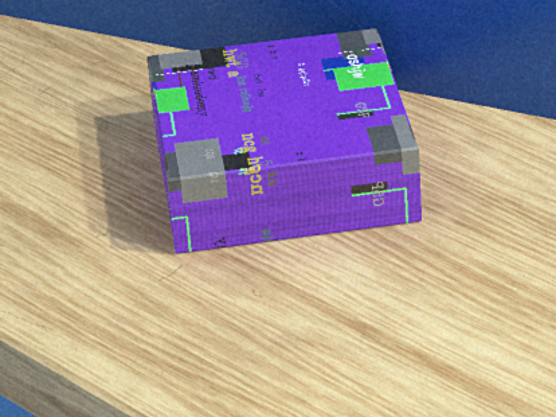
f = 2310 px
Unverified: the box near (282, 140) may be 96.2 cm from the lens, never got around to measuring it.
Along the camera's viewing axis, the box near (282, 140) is 82.5 cm out.
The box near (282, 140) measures 8.9 cm across.
